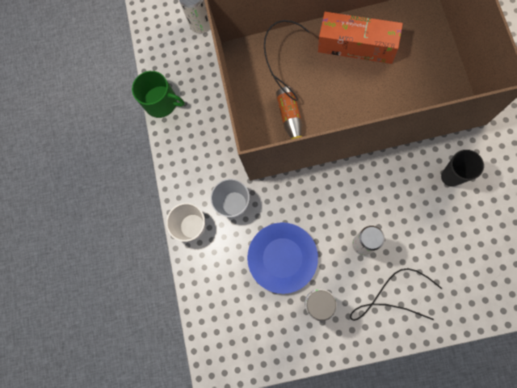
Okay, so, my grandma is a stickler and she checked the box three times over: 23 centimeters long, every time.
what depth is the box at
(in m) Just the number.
1.334
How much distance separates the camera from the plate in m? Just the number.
1.306
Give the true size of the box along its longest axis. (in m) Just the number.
0.23
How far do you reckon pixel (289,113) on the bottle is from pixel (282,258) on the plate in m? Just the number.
0.429
